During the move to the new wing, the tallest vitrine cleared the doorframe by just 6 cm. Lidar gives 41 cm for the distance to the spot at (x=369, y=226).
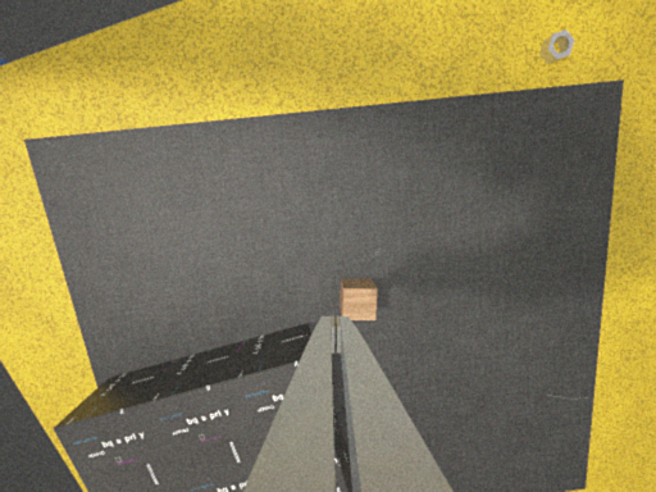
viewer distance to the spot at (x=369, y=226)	41 cm
